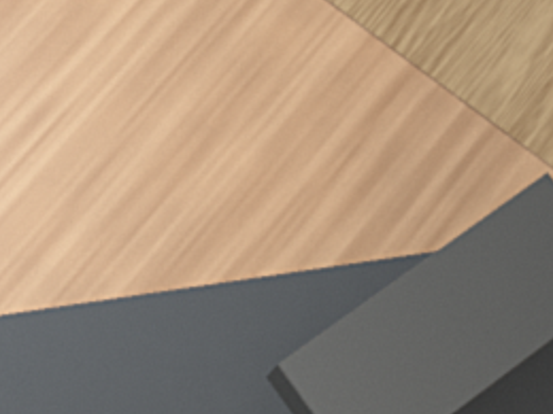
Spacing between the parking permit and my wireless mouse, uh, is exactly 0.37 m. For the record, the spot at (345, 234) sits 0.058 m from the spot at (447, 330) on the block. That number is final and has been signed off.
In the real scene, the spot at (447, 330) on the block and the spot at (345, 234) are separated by 0.058 m, point to point.
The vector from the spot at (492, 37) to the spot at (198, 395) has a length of 0.846 m.
